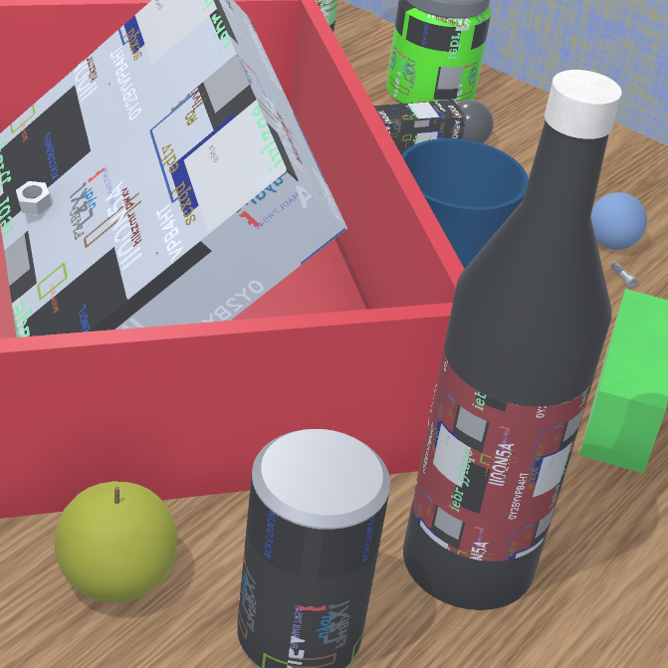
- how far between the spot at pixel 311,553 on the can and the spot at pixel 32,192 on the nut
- Around 36.2 cm
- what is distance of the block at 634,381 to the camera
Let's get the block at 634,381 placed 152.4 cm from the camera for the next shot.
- Around 83.4 cm
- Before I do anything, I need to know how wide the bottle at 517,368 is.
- Around 7.4 cm
